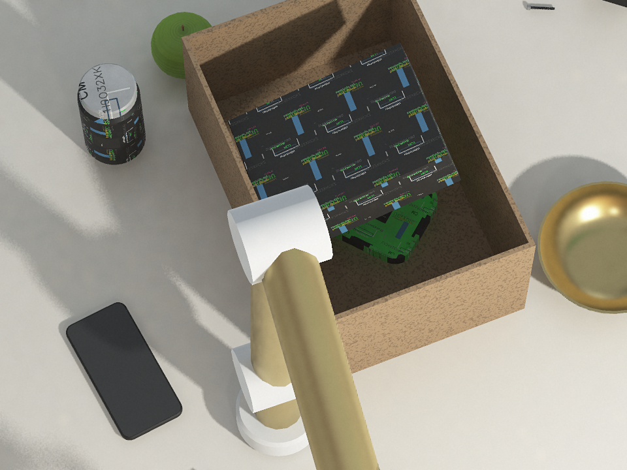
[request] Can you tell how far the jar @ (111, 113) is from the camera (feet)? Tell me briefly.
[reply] 9.5 feet or so.
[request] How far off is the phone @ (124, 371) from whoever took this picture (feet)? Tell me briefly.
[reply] Looks like 9.4 feet.
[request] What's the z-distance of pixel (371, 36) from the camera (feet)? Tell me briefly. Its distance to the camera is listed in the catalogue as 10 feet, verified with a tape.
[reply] From what you told me, 10 feet.
